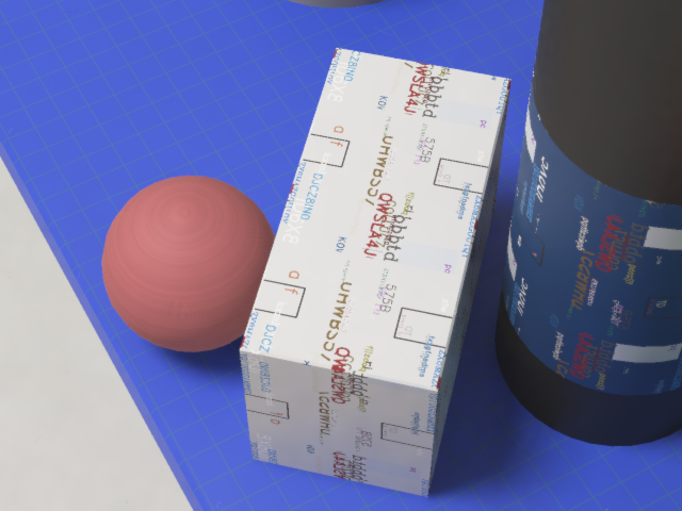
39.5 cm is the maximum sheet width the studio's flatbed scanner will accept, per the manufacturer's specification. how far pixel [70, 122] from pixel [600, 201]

28.4 cm

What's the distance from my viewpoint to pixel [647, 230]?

47 cm

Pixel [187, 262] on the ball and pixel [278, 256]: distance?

4.1 cm

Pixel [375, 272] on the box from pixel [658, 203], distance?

11.2 cm

